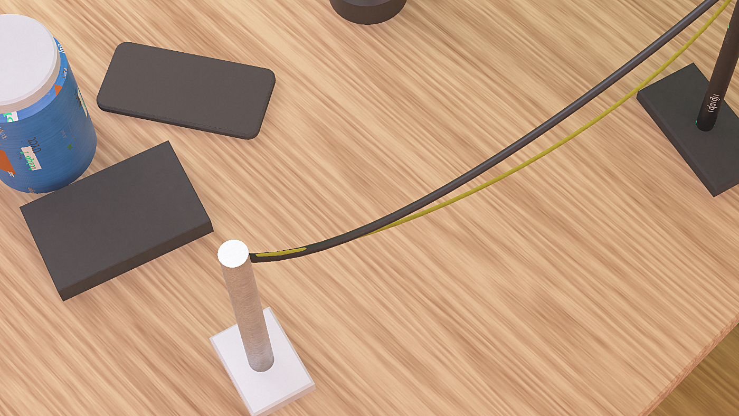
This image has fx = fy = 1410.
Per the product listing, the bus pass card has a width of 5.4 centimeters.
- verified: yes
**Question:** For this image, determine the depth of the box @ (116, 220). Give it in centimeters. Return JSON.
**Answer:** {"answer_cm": 111.3}

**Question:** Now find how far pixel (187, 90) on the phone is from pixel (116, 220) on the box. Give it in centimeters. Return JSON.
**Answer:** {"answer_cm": 13.7}

